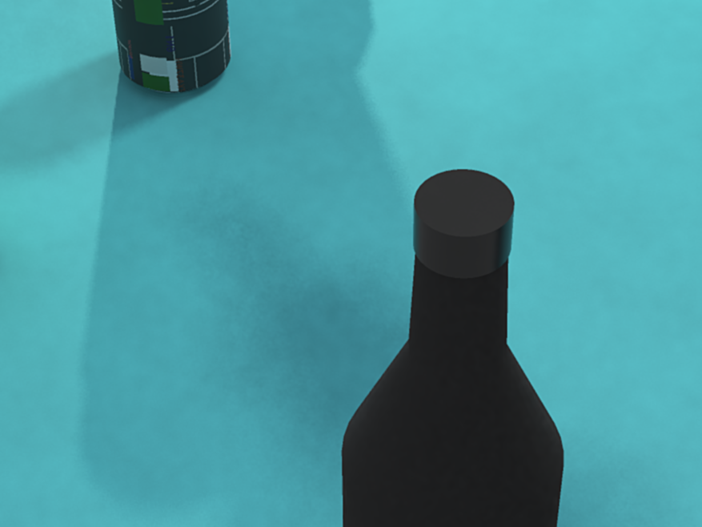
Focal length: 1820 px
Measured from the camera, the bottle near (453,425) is 58 cm away.
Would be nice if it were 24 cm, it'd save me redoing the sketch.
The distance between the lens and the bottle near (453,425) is 58 cm.
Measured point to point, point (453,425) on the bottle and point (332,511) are 26.9 cm apart.
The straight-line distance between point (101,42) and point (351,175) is 19.4 cm.
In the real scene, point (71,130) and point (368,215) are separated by 18.4 cm, point to point.
